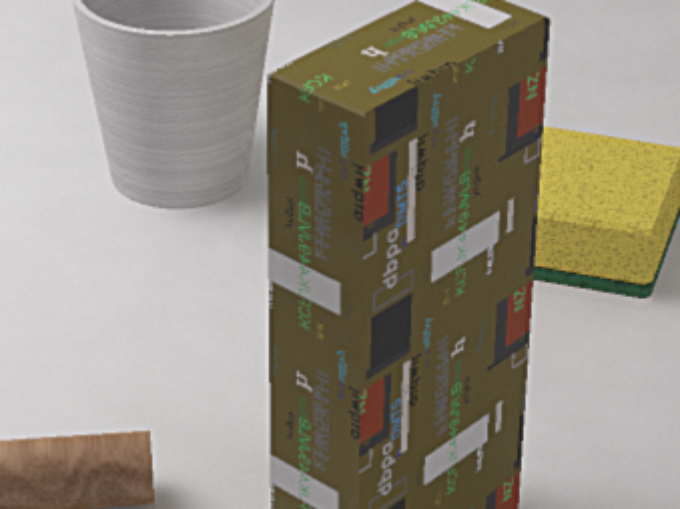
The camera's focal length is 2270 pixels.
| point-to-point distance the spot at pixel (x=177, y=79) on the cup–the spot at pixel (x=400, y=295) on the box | 26 centimetres |
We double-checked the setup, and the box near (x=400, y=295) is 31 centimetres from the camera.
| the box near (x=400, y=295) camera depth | 31 centimetres |
